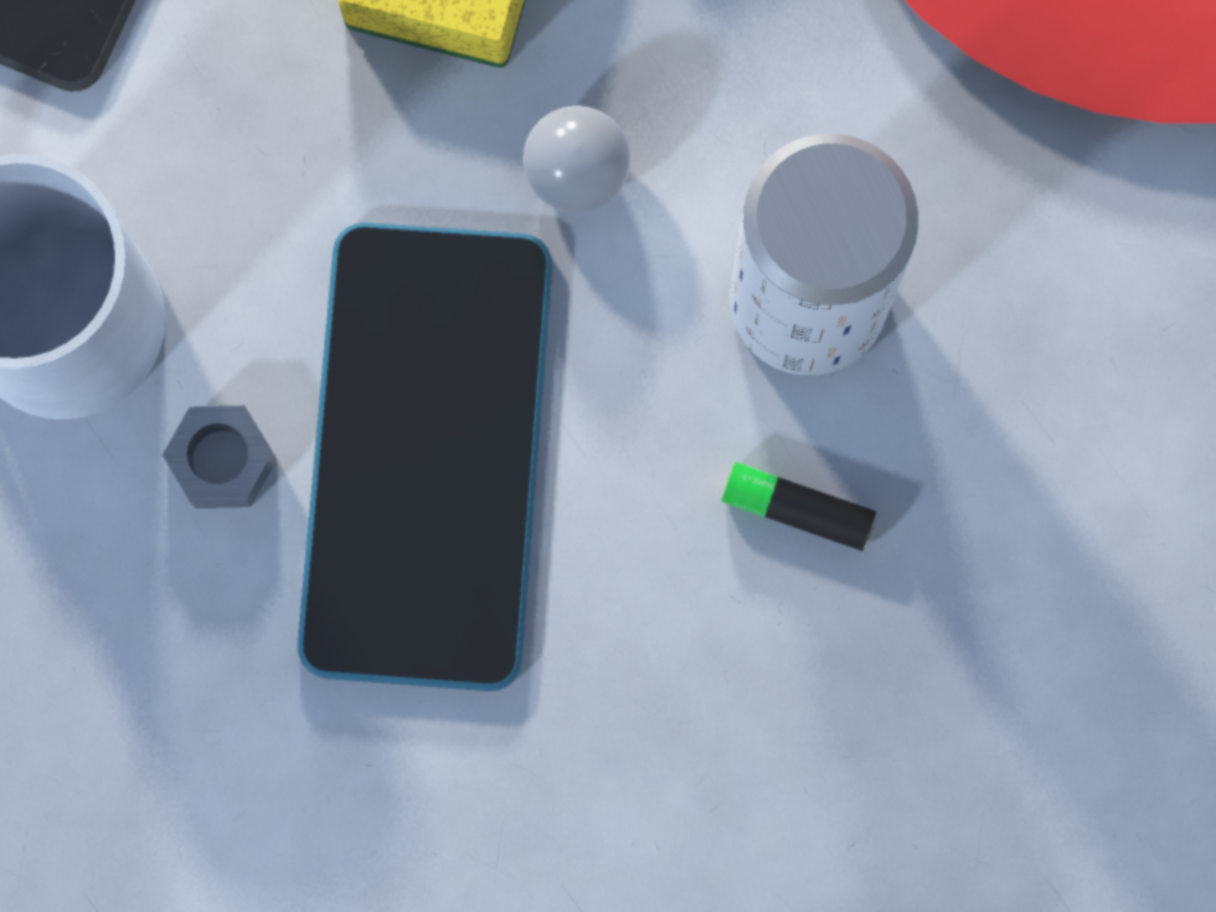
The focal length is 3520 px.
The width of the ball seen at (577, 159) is 36 mm.
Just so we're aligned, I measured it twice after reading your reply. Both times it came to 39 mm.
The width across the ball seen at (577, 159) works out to 39 mm.
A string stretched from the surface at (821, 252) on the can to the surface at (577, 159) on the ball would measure 147 mm.
